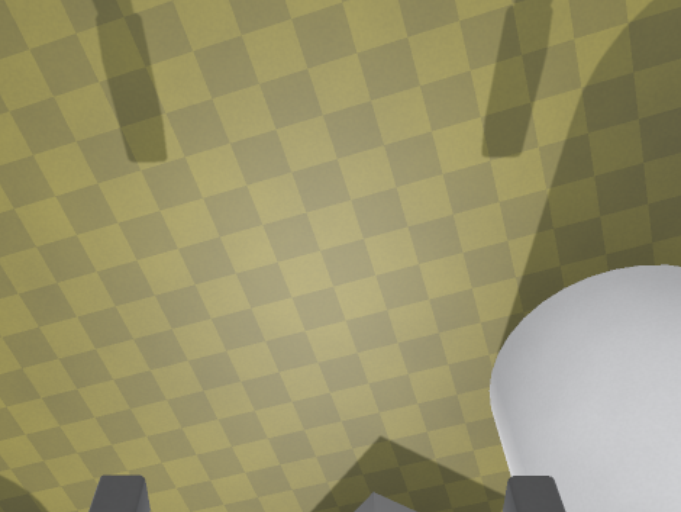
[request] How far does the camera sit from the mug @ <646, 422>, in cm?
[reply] 14.9
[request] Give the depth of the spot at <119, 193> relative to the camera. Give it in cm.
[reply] 17.4
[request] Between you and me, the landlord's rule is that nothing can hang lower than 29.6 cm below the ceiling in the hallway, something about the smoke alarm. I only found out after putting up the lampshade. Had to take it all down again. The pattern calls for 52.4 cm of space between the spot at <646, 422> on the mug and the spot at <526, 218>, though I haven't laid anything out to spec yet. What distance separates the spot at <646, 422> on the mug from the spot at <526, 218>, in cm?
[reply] 5.4
